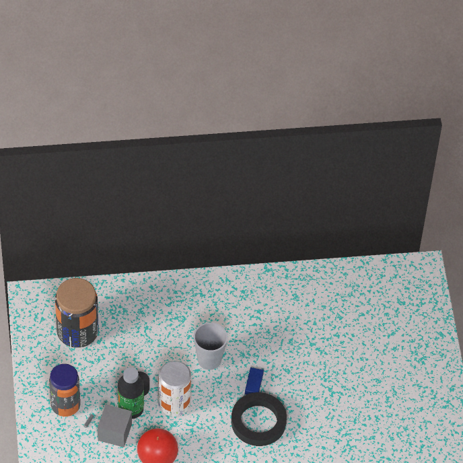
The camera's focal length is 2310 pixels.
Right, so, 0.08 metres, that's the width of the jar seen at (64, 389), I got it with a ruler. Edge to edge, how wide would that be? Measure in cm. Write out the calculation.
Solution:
True size ≈ 8.0 cm (given)
Answer: 8.0 cm
